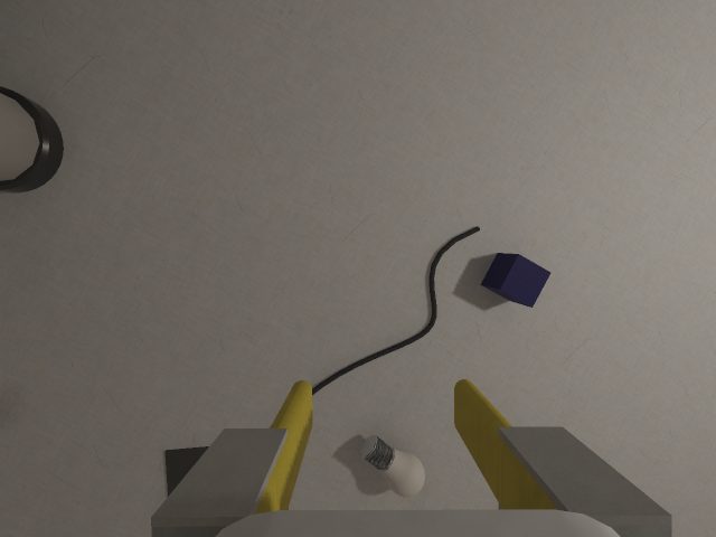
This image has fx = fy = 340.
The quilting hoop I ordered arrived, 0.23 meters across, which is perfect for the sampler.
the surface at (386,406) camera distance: 0.37 meters
